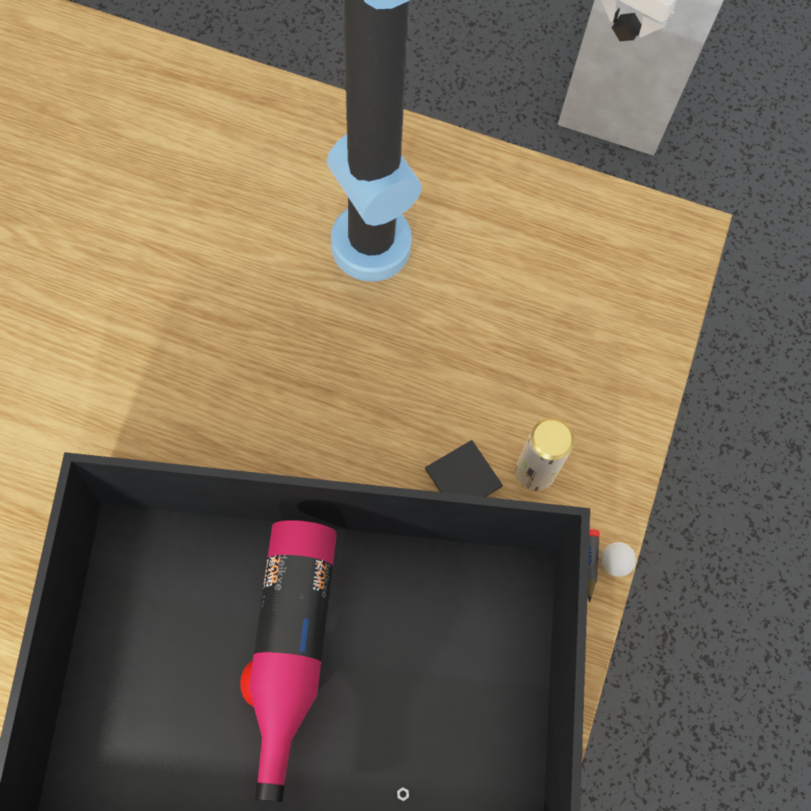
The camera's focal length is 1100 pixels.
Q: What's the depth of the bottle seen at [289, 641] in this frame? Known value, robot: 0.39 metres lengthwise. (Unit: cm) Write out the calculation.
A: Real size = 39.0 cm (as stated)
Endpoints: (267, 801), (307, 521)
Size in pixels = √((307 - 267)² + (801 - 521)²) = 283 px
Depth = focal length × real size / size in pixels = 1100 × 39.0 / 283 = 151.6 cm
